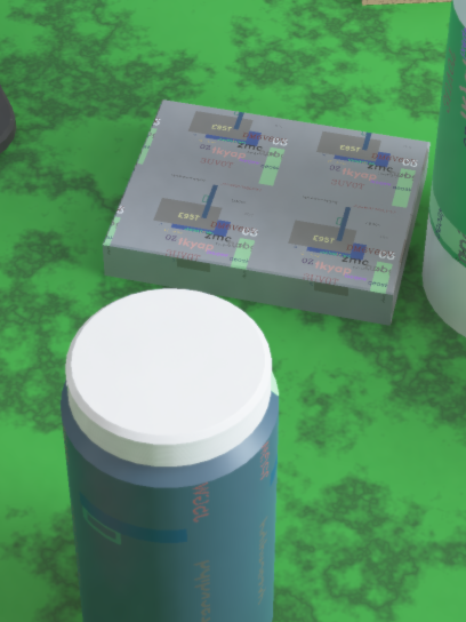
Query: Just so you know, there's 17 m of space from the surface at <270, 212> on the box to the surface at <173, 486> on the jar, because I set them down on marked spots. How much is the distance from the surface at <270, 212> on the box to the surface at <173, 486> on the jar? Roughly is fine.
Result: It looks closer to 0.26 m, so I'd double-check that 17 m.
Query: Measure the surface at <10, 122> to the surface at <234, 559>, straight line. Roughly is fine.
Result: Roughly 0.32 m.
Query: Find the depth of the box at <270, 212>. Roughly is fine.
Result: Roughly 0.79 m from the viewpoint.
